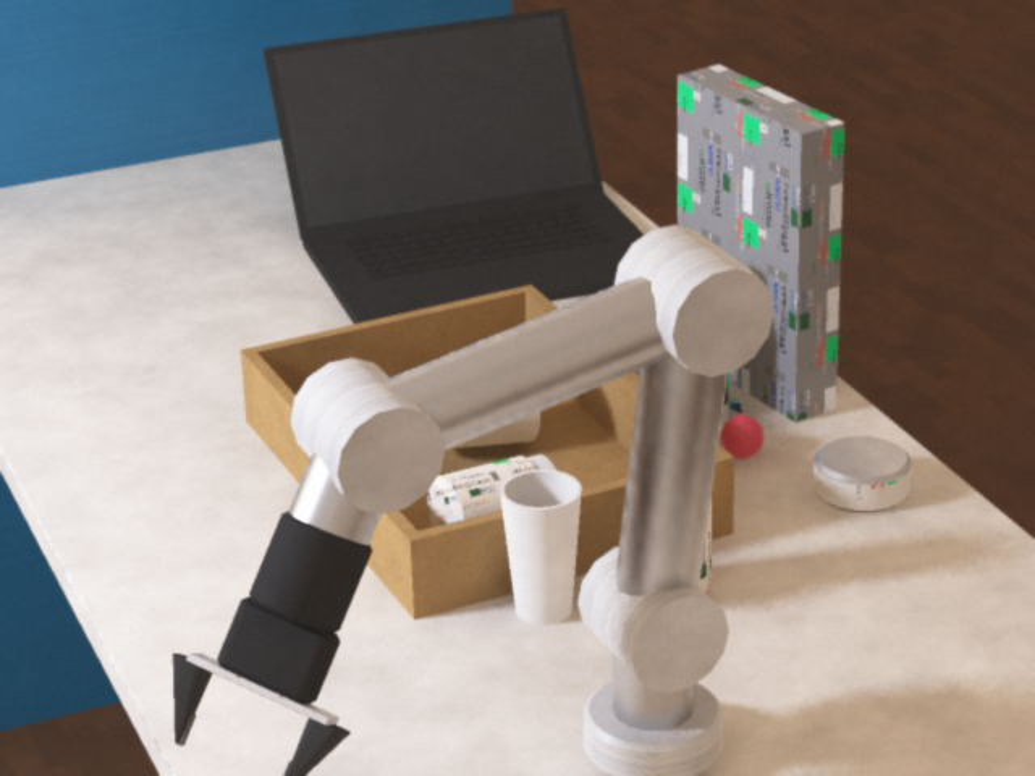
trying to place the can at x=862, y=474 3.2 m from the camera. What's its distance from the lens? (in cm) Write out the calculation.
True span ≈ 8.3 cm
Edge pixels: (814, 474), (909, 474)
Apparent span = 909 - 814 = 95 px
Focal length ≈ 2670 px
Depth = focal length * true span / apparent span = 2670 * 8.3 / 95 = 233.3 cm
